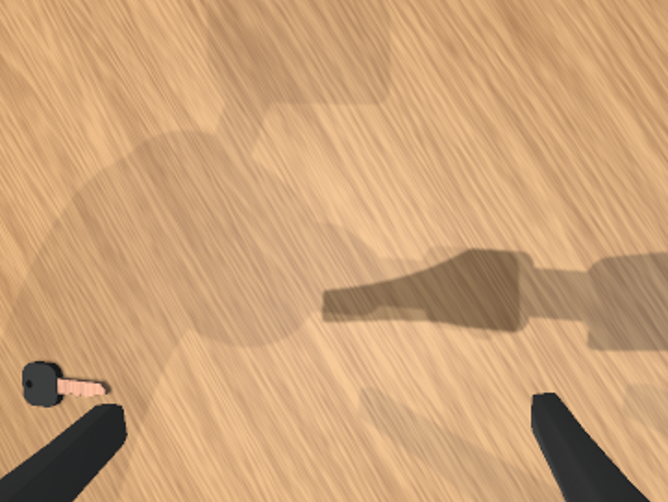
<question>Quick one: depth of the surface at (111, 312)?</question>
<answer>Around 24.6 cm.</answer>
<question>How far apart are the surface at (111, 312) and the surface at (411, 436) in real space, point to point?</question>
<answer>Around 14.9 cm.</answer>
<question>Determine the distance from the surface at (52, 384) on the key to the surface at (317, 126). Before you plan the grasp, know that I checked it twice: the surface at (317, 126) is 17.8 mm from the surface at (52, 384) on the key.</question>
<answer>Roughly 17.8 cm. The 17.8 mm figure must have the wrong number or unit.</answer>
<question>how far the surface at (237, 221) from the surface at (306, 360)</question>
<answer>Around 6.5 cm.</answer>
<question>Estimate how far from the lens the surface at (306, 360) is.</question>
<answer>Around 20.9 cm.</answer>
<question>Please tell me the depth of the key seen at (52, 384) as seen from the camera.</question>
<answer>Around 25.7 cm.</answer>
